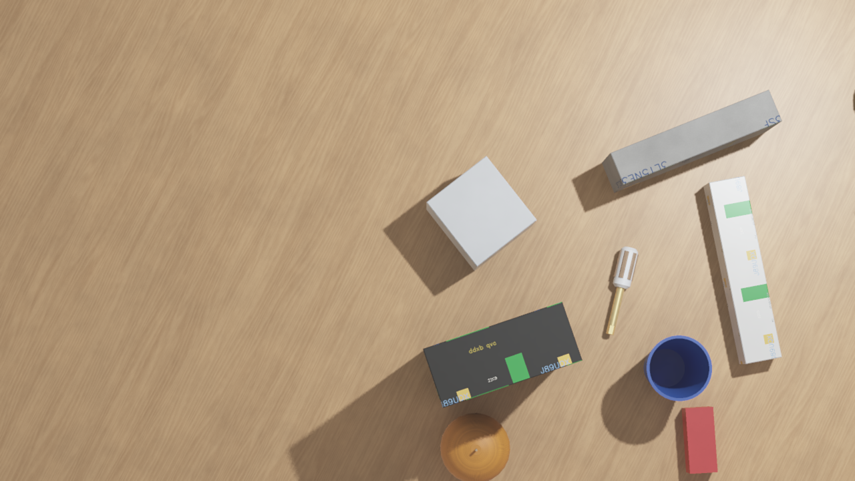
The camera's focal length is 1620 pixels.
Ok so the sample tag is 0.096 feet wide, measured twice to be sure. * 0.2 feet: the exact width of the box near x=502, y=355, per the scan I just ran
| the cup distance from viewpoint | 6 feet |
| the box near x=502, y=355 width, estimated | 0.2 feet |
